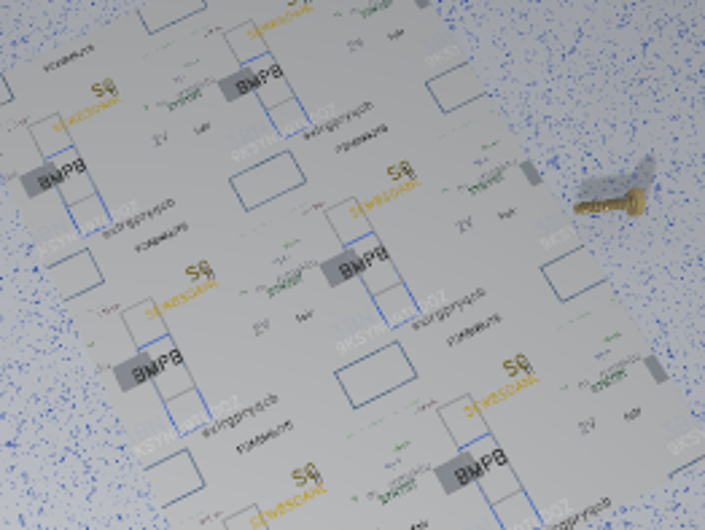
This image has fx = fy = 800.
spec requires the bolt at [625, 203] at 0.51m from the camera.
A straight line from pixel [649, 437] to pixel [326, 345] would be 0.136m long.
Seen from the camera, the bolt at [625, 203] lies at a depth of 0.363m.
